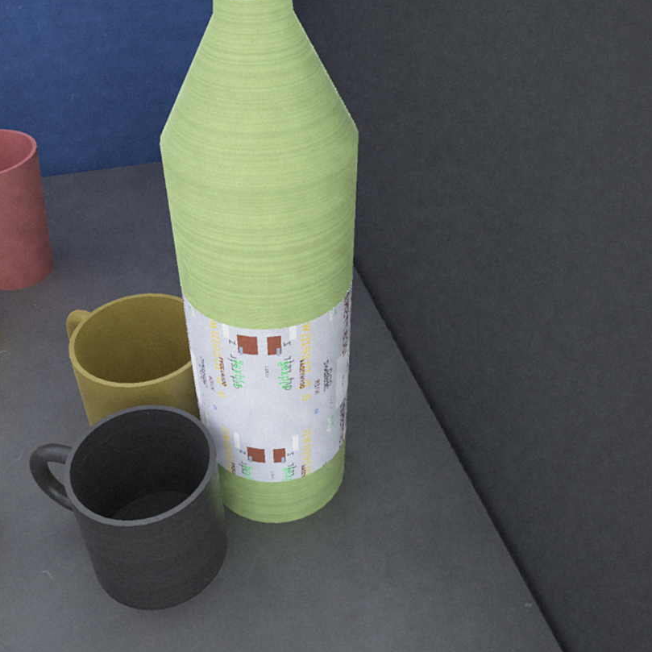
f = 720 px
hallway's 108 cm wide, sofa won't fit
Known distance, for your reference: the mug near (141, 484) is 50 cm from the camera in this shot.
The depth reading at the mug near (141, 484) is 50 cm.
